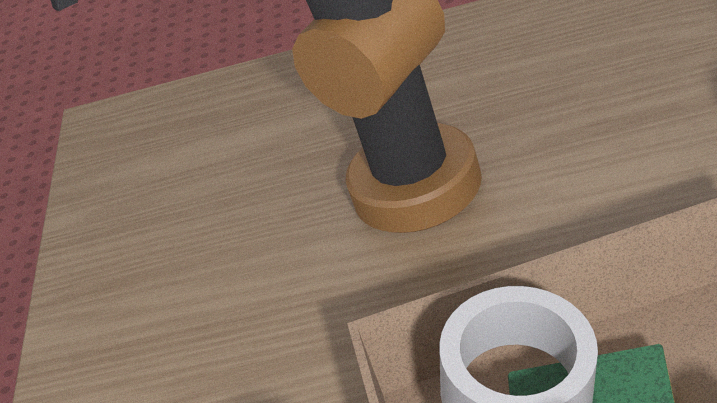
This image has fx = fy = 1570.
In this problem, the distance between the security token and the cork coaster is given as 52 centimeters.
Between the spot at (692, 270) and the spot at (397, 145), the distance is 27 centimeters.
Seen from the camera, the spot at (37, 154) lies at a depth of 311 centimeters.
